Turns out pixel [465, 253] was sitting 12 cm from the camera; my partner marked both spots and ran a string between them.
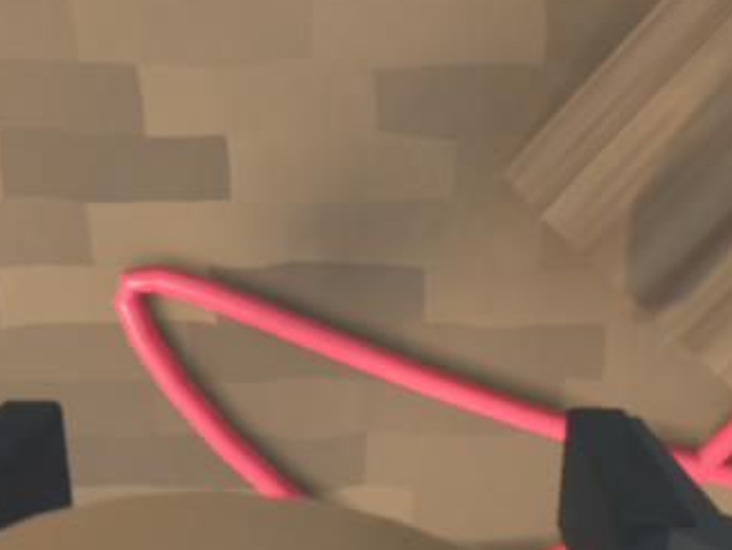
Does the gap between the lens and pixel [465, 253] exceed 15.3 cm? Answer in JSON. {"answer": false}
